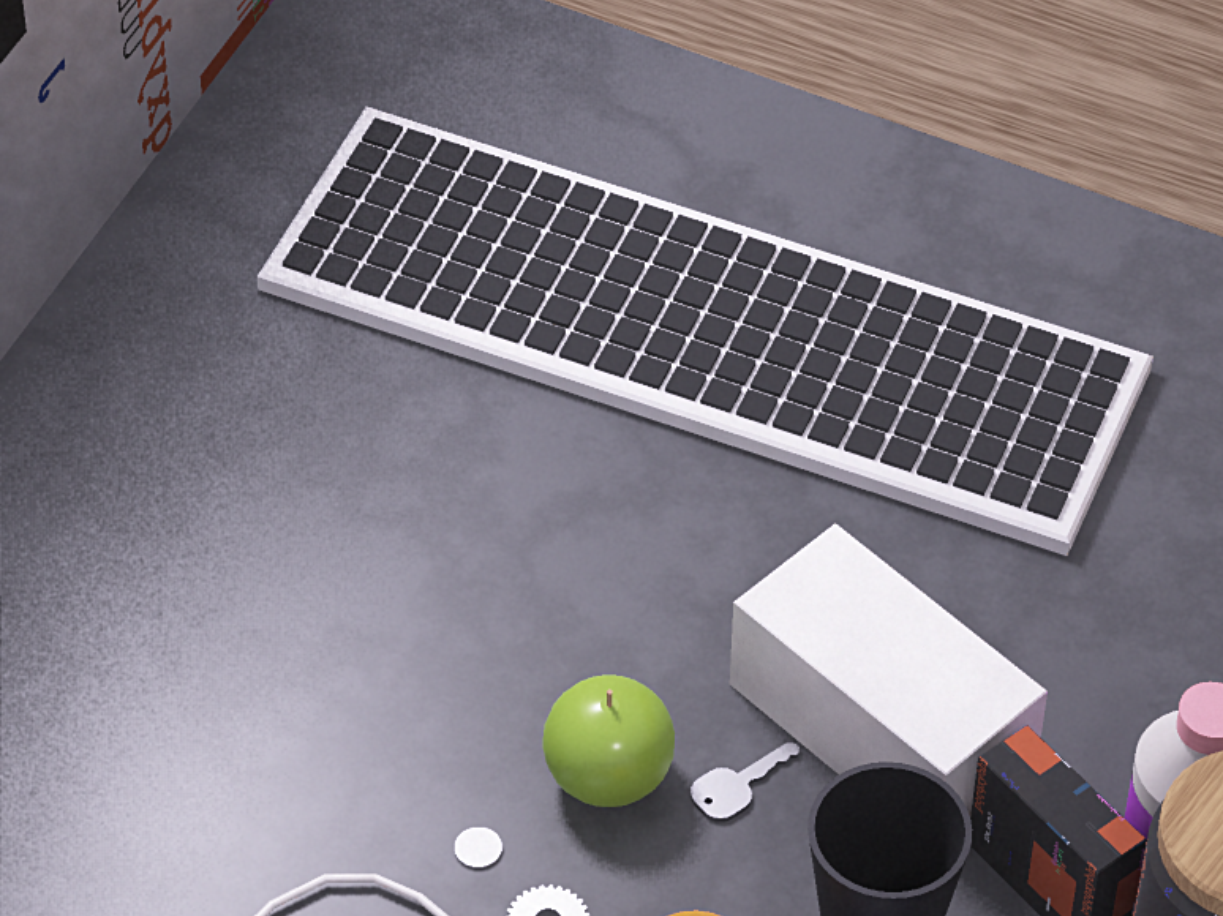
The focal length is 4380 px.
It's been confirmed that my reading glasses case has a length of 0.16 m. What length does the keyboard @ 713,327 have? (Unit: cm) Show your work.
Distance ≈ 219.7 cm
Edges: (310, 193), (1111, 456)
Size in the image = √((1111 - 310)² + (456 - 193)²) = 843 px
True size = distance · size in the image / focal length = 219.7 · 843 / 4380 = 42.3 cm
